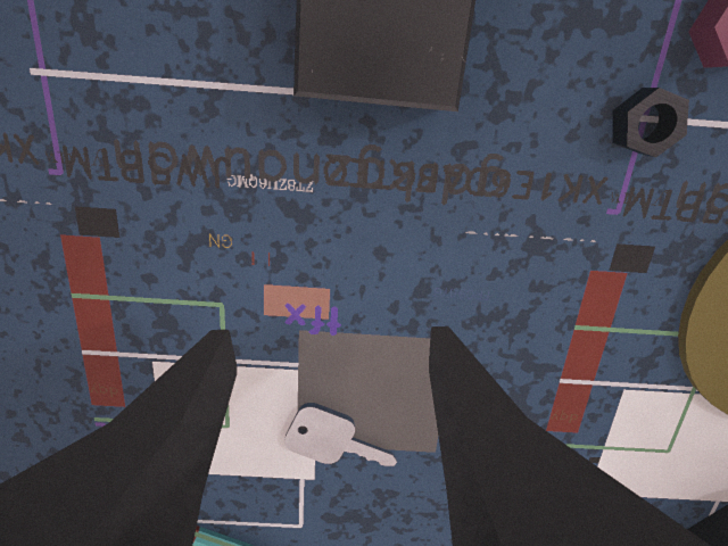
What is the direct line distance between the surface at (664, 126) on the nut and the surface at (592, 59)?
2.8 cm
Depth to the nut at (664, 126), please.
13 cm
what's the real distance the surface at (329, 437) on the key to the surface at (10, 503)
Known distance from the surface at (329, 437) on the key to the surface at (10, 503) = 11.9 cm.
11.9 cm
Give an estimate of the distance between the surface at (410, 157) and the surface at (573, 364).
9.5 cm
